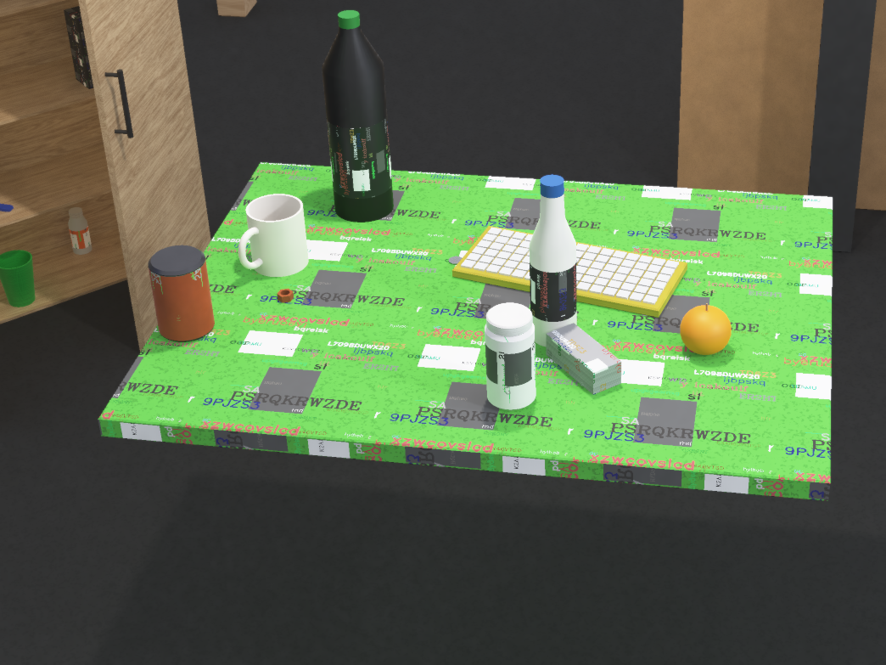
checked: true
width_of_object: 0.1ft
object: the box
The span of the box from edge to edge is 0.1ft.
